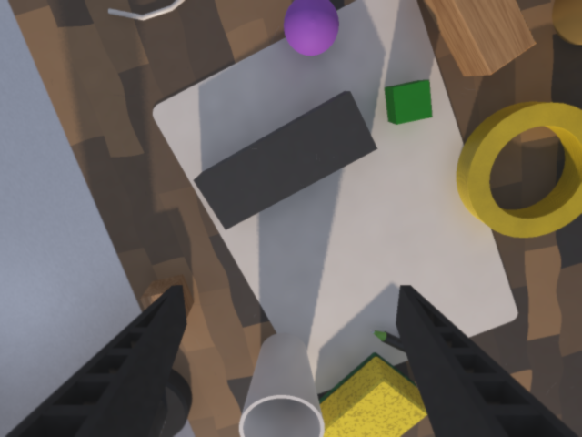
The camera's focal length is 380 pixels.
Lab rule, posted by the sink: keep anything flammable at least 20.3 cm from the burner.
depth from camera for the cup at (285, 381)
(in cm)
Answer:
31 centimeters
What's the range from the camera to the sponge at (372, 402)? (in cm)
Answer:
36.2 centimeters
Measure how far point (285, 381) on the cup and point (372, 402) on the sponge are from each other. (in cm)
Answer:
10.6 centimeters
